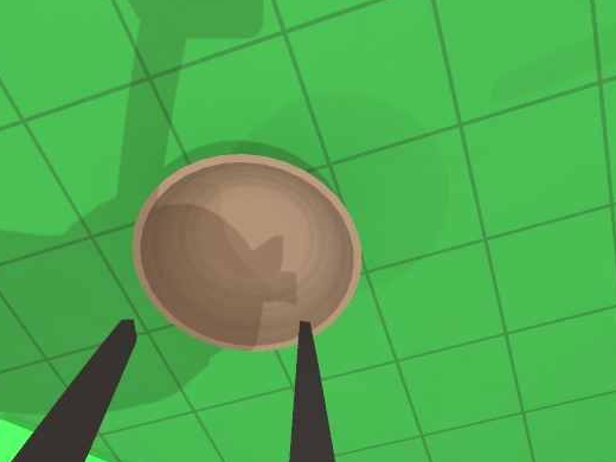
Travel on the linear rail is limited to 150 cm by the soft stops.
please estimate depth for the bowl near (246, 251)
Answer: That's 25 cm.
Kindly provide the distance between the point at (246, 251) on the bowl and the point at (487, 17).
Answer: approx 13 cm
